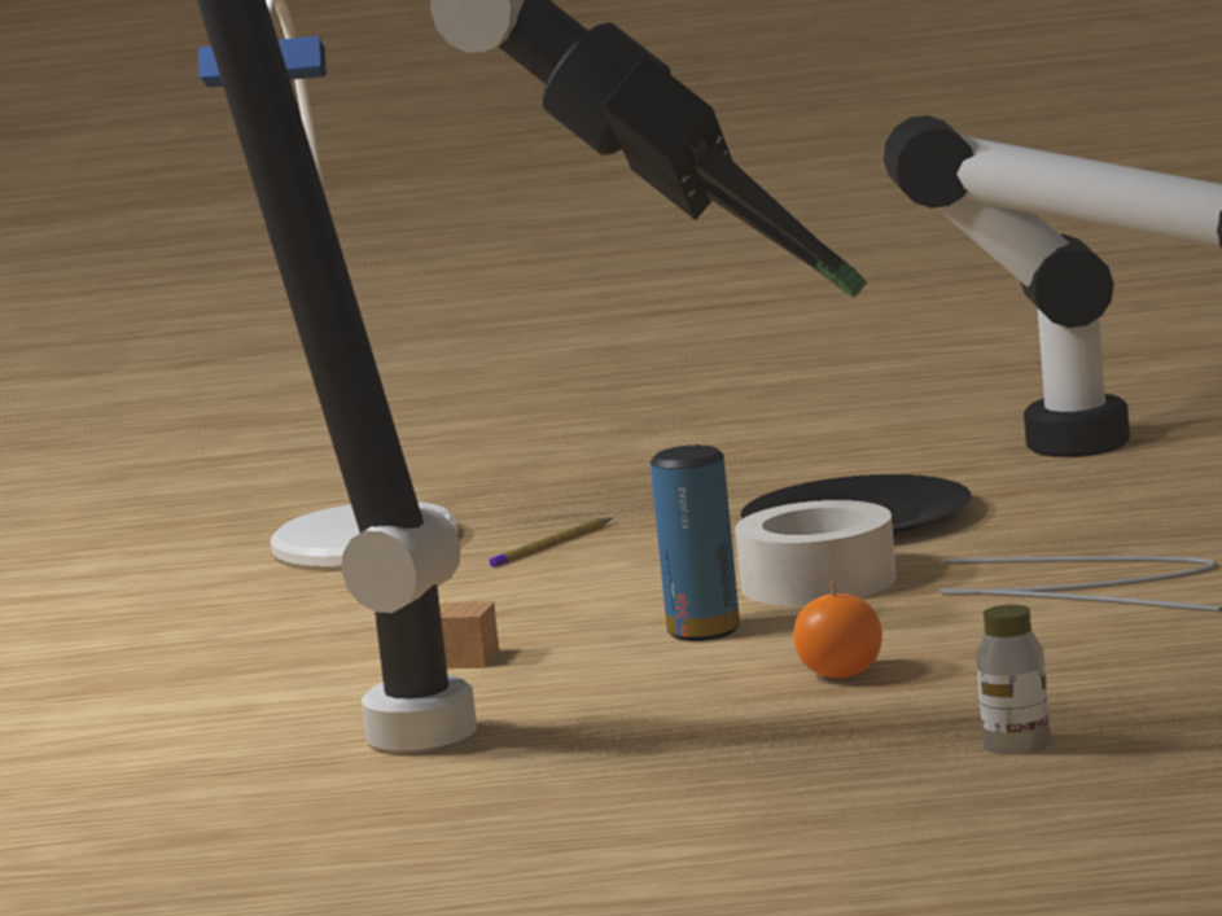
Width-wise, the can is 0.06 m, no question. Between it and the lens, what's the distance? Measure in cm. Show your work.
True size ≈ 6.0 cm, as given
Edges: (659, 546), (731, 539)
Apparent size = √((731 - 659)² + (546 - 539)²) = 72 px
Focal length ≈ 4250 px
Distance = focal length · true size / apparent size = 4250 · 6.0 / 72 = 354.2 cm
